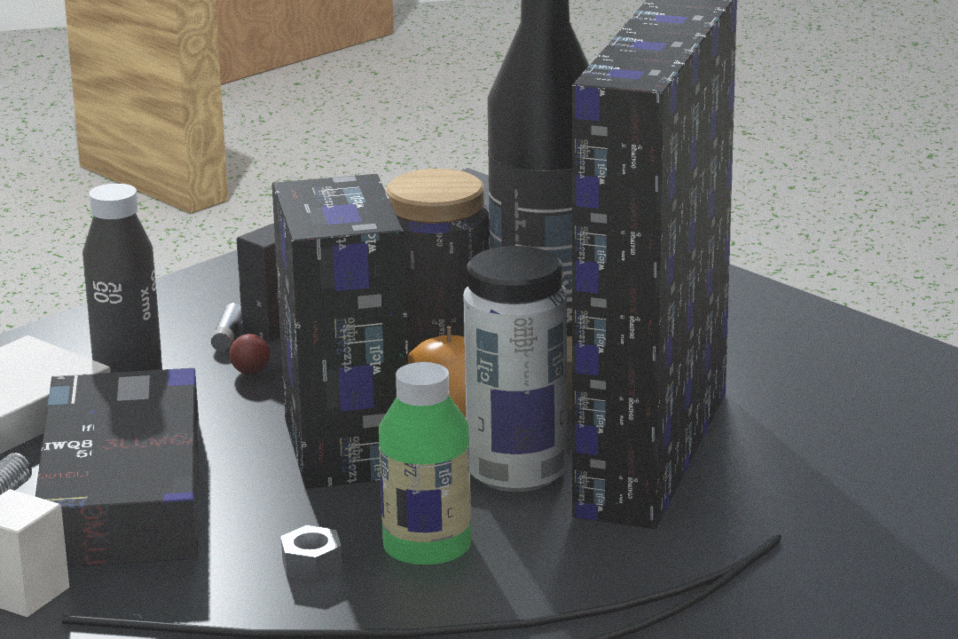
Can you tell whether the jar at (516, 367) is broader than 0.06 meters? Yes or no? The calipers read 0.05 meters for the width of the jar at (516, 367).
no
